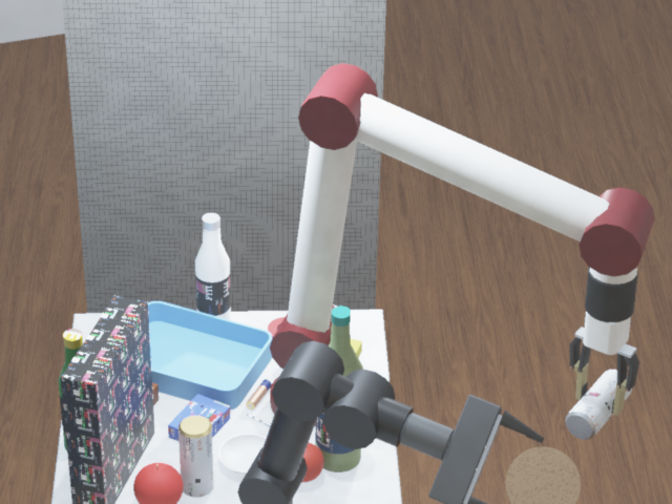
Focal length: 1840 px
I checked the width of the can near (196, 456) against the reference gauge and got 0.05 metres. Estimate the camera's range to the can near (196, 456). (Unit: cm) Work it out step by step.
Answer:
Actual size ≈ 5.0 cm, as given
Edges: (180, 457), (212, 456)
Size in the image = √((212 - 180)² + (457 - 456)²) = 32 px
Distance from the camera = focal length × actual size / size in the image = 1840 × 5.0 / 32 = 287.5 cm
